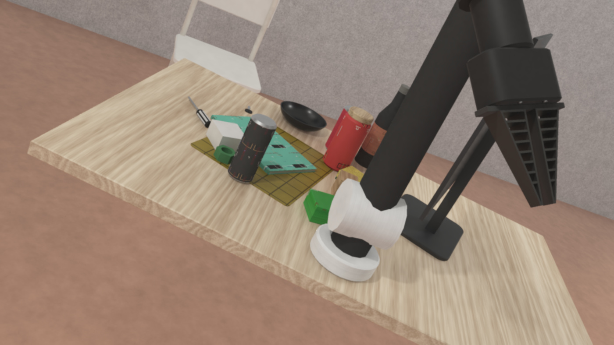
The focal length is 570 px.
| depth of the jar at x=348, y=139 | 134.3 cm |
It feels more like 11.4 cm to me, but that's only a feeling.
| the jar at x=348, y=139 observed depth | 134.3 cm |
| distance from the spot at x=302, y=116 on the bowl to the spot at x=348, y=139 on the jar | 27.8 cm |
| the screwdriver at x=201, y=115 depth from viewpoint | 129.4 cm |
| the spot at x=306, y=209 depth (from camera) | 115.2 cm |
